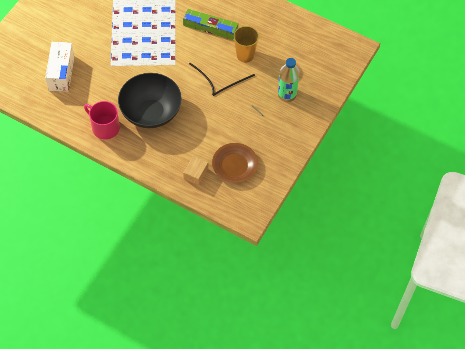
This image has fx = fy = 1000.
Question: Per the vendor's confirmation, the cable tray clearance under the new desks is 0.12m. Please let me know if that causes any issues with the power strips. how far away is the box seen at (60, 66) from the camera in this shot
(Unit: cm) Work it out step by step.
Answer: True size ≈ 15.8 cm
Edge pixels: (56, 90), (63, 42)
Size in the image = √((63 - 56)² + (90 - 42)²) = 49 px
Depth = focal length · true size / size in the image = 1000 · 15.8 / 49 = 322.4 cm
